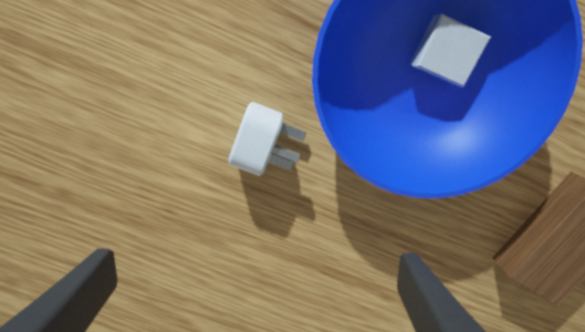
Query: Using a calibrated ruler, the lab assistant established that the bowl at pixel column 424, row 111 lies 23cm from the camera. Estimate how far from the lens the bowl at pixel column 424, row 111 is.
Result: 23cm
